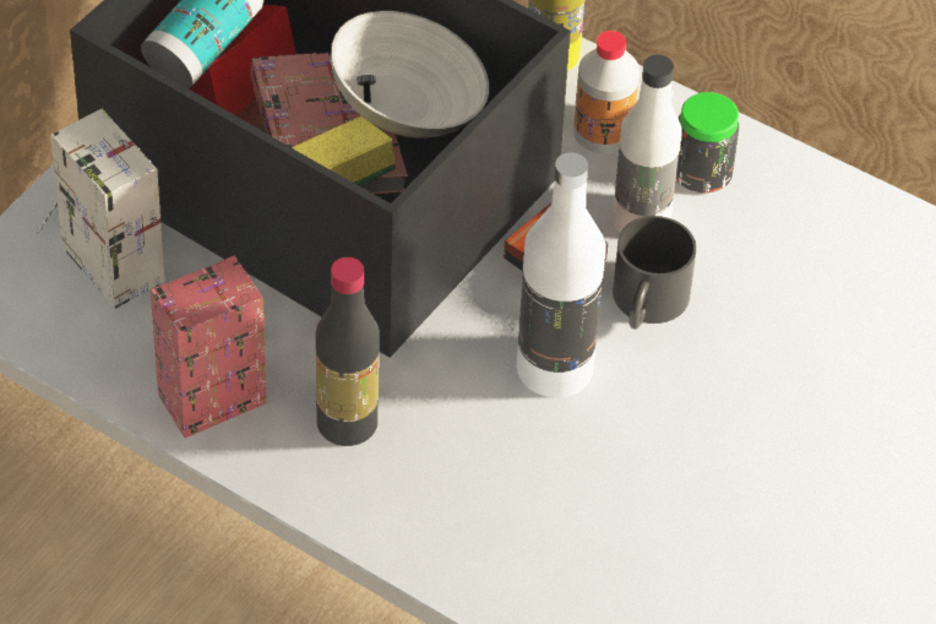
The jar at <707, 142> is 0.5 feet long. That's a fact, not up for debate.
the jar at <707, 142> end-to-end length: 0.5 feet
